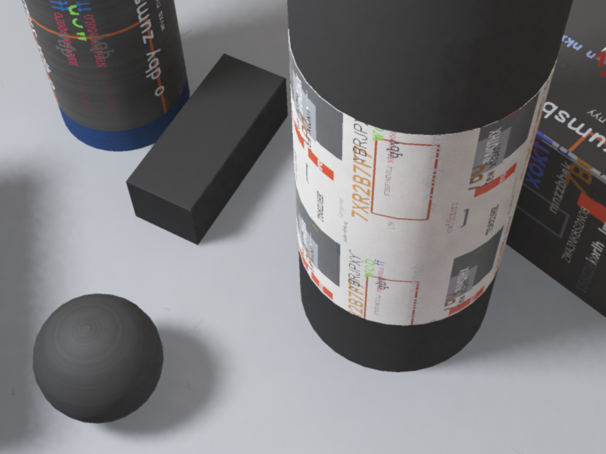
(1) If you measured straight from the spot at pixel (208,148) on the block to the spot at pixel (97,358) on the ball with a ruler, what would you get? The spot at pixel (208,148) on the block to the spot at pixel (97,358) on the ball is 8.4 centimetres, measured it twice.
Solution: 8.4 centimetres
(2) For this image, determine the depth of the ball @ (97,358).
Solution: 27.2 centimetres
